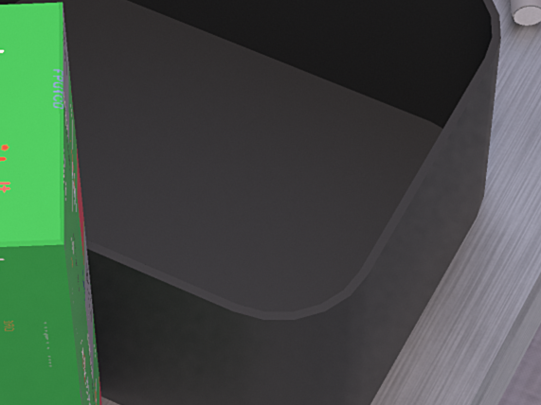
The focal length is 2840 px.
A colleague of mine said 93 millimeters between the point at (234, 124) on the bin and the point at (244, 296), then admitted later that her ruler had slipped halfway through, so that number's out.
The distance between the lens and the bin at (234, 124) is 865 millimeters.
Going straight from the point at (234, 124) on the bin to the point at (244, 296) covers 63 millimeters.
